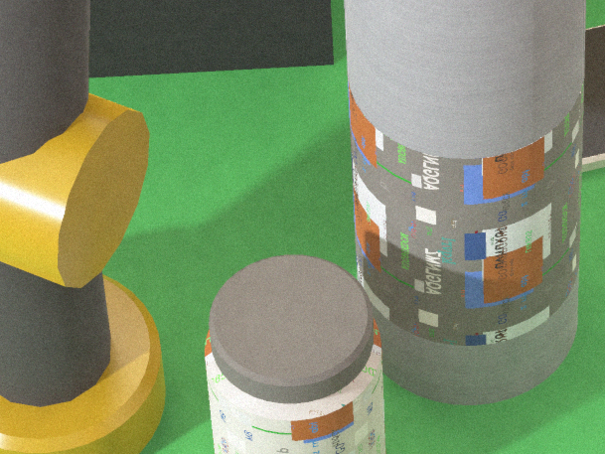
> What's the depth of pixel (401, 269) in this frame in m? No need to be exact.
about 1.5 m
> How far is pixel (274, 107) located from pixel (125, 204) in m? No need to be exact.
about 0.2 m
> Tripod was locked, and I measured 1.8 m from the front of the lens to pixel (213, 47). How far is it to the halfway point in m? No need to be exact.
0.9 m
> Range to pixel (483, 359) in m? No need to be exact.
about 1.7 m
